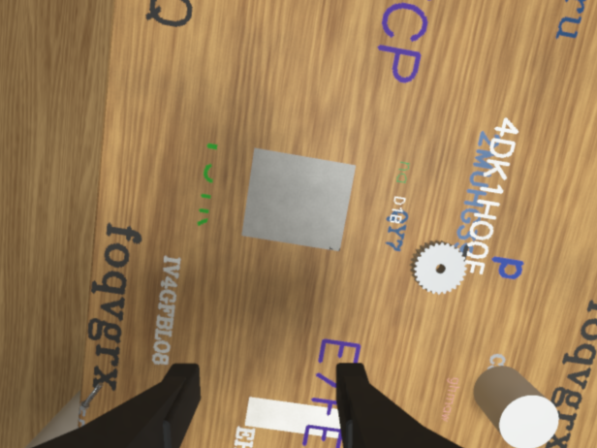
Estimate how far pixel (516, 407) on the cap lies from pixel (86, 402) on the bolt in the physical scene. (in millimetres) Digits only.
241
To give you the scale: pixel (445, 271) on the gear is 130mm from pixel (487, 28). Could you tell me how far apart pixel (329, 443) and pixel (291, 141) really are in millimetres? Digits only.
185
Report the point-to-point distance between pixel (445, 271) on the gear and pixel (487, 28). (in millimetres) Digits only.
130
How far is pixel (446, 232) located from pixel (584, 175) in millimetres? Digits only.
83
